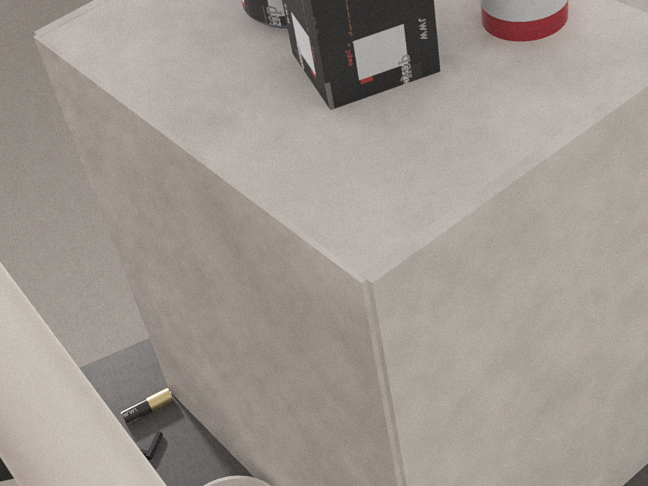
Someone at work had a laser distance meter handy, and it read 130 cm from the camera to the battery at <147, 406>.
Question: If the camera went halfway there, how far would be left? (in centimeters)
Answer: 65

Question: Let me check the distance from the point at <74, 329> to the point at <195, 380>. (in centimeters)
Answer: 170.4

